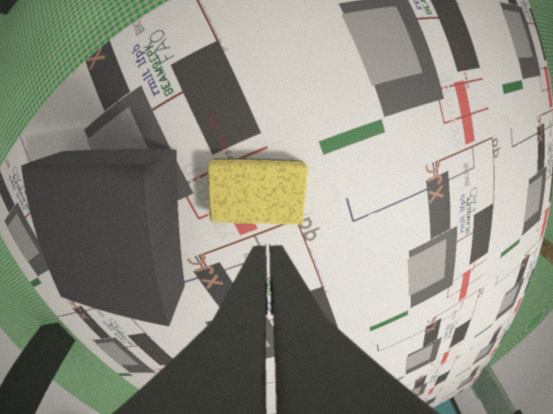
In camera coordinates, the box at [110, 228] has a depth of 161 mm.
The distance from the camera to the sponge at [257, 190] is 205 mm.
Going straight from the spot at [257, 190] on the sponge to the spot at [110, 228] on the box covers 131 mm.
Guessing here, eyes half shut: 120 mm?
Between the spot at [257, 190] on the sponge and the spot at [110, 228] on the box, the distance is 131 mm.
